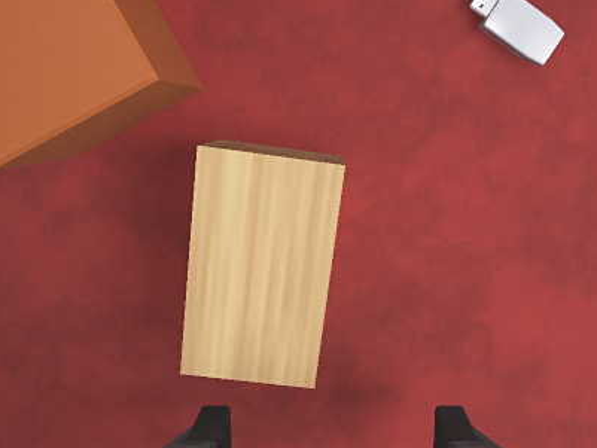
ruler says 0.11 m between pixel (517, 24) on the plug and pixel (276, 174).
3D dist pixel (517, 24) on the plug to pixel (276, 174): 0.11 m
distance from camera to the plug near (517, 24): 0.195 m
